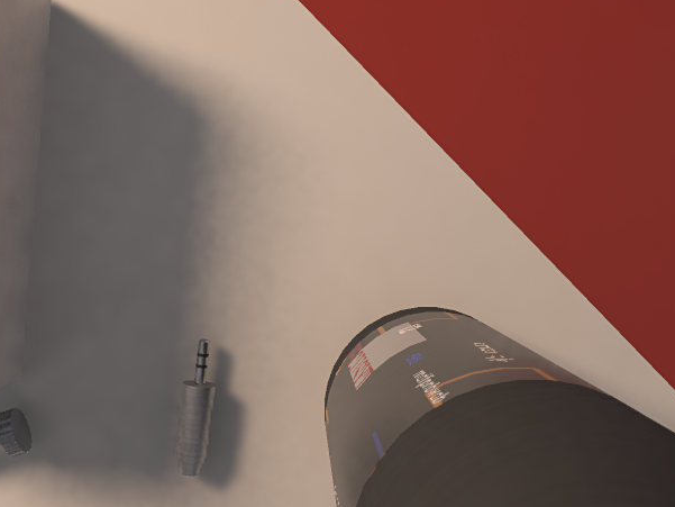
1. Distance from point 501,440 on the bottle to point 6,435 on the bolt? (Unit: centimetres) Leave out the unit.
17.7
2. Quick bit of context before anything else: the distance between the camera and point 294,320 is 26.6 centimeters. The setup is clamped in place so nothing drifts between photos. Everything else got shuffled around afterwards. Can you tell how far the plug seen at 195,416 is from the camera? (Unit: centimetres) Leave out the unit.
25.6
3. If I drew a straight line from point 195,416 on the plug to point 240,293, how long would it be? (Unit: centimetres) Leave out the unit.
4
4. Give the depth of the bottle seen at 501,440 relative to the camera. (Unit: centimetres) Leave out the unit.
12.5
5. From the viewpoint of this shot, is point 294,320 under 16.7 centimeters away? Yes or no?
no
